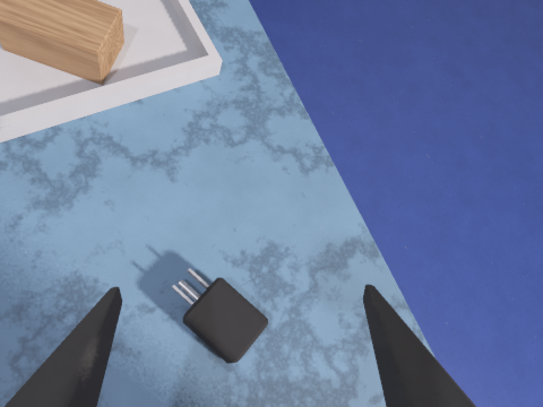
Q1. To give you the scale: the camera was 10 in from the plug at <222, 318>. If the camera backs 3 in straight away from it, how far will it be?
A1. 13 in

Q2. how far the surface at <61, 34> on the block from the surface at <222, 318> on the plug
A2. about 8 in

